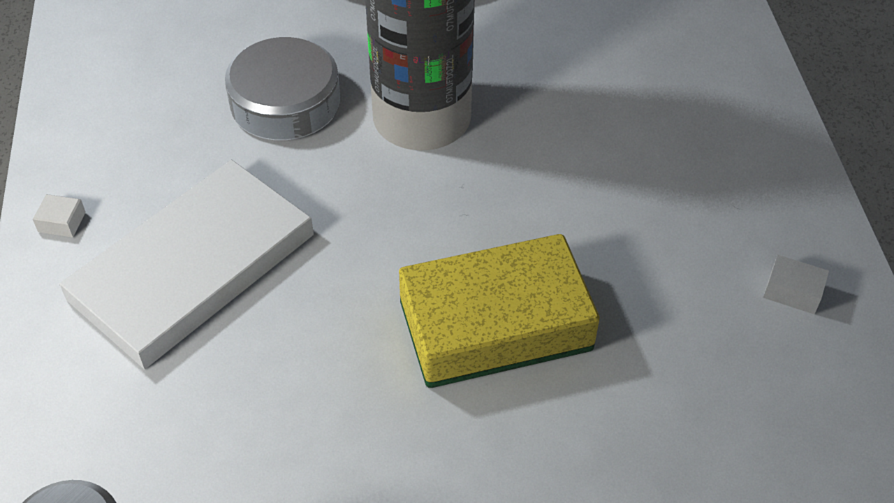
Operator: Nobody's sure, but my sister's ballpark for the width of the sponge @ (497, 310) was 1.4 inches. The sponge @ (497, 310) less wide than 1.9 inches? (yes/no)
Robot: No
